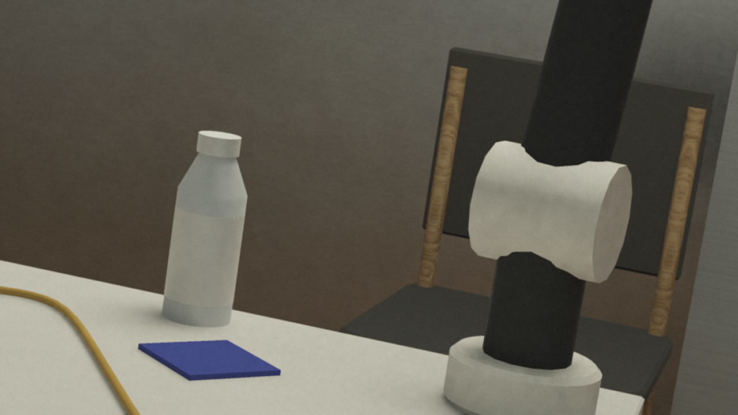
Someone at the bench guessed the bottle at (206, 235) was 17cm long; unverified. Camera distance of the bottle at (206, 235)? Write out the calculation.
Real size: about 13.7 cm
Edge pixels: (194, 325), (220, 132)
Size in the image = sqrt((220 - 194)^2 + (325 - 132)^2) = 195 px
Focal length: about 1640 px
Distance = focal length * real size / size in the image = 1640 * 13.7 / 195 = 115.2 cm
